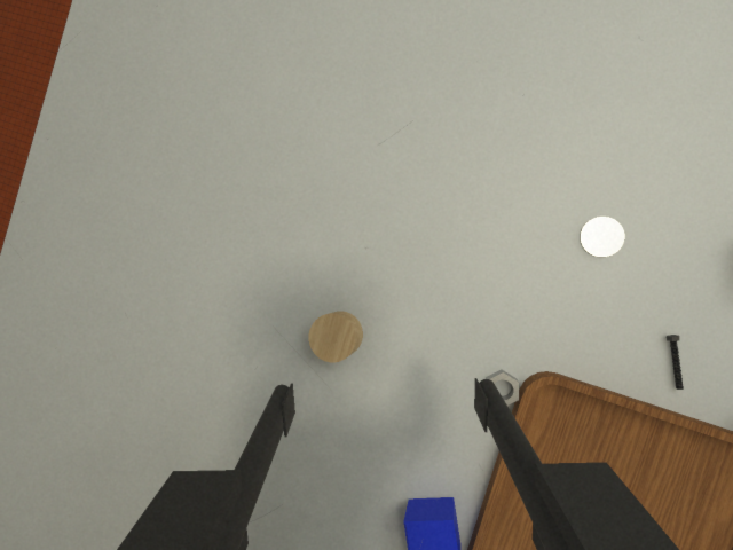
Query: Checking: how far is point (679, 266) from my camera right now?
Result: ~255 mm
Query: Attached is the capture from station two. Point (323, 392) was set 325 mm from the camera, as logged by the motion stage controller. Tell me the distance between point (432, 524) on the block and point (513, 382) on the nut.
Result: ~107 mm
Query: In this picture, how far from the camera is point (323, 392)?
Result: 325 mm
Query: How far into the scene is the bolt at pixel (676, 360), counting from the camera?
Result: ~271 mm
